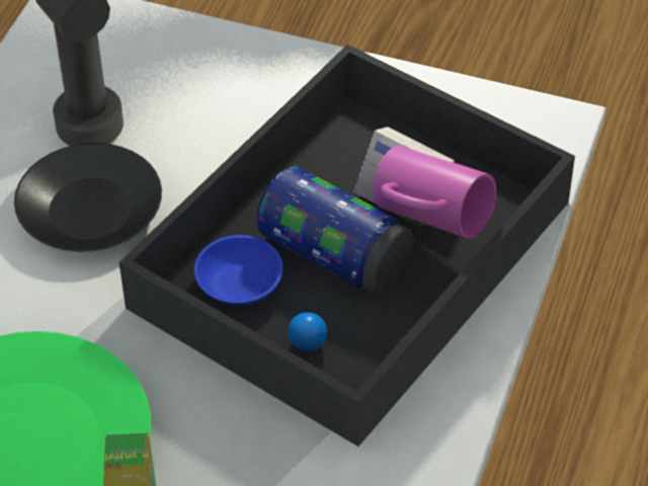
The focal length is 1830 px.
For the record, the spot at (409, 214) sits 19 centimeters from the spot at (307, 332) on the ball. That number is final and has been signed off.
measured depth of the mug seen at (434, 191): 212 centimeters
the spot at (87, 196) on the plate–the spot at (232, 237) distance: 21 centimeters
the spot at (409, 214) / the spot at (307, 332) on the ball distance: 19 centimeters
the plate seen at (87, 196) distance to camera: 229 centimeters
